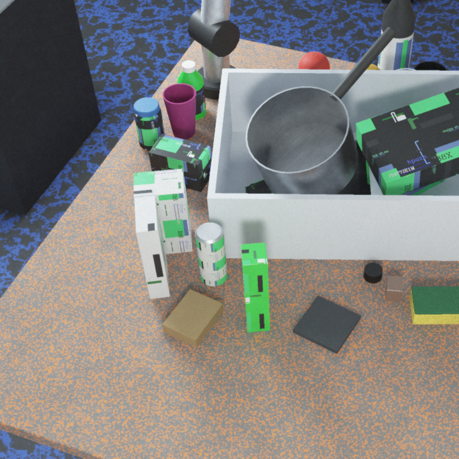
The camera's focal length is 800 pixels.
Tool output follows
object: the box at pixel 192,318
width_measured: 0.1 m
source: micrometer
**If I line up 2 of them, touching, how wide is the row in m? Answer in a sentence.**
That comes to 0.2 m.

